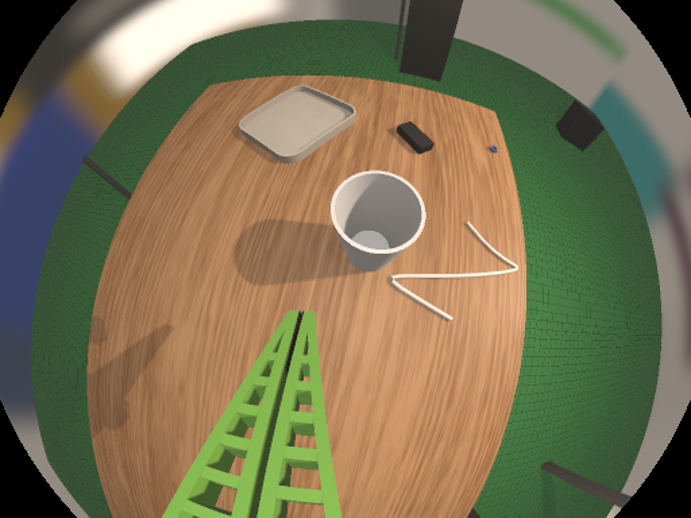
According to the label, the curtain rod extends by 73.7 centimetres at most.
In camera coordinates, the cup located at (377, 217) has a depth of 23.2 centimetres.
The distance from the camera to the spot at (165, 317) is 23.1 centimetres.
